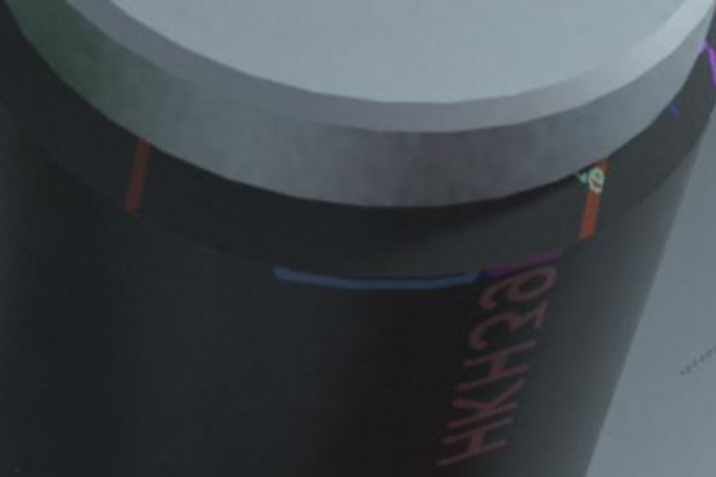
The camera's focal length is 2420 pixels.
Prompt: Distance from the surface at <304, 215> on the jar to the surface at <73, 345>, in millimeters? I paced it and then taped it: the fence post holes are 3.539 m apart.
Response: 38 millimeters.

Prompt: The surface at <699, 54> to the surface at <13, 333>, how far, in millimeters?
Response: 84 millimeters.

